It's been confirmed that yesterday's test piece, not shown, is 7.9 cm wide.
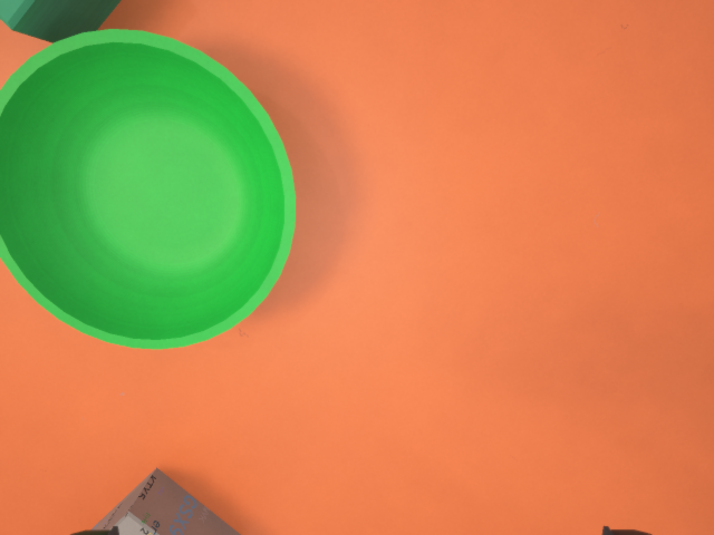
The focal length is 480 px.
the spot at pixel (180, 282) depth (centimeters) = 15.3
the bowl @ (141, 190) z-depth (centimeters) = 14.9
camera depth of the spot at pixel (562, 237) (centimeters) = 15.5
